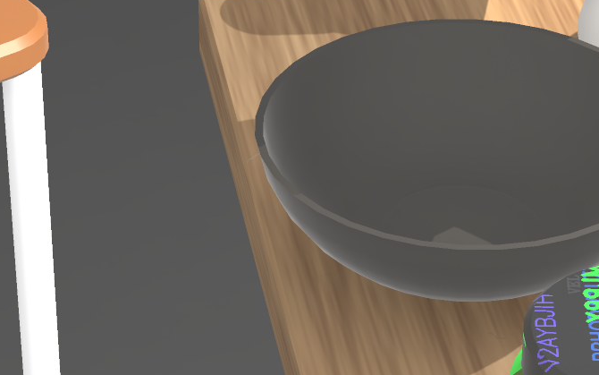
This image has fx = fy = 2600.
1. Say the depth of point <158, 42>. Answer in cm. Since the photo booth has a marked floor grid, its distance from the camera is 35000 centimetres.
Roughly 270.4 centimetres. The 35000 centimetres figure must have the wrong number or unit.
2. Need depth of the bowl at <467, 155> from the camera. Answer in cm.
About 100.5 centimetres
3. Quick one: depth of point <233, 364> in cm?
About 225.5 centimetres
